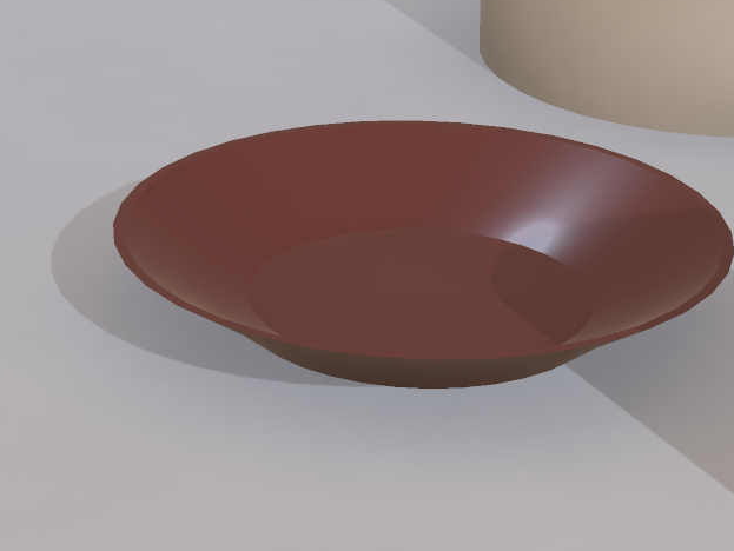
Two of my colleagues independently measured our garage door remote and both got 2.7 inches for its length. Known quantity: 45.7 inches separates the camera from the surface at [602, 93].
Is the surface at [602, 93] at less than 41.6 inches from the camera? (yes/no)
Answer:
No.
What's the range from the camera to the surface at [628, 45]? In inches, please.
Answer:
Roughly 45.1 inches.
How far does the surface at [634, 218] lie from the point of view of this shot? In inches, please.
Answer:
Roughly 39.6 inches.
